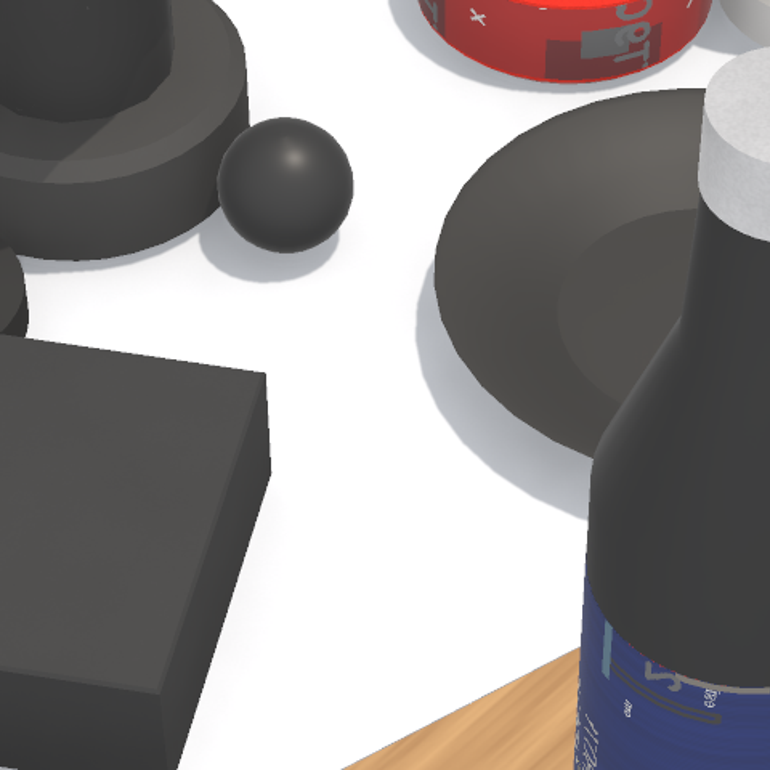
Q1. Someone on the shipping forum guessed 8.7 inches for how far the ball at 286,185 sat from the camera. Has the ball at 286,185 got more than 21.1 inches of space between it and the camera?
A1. Yes.

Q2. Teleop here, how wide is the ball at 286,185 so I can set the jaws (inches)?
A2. Around 1.3 inches.

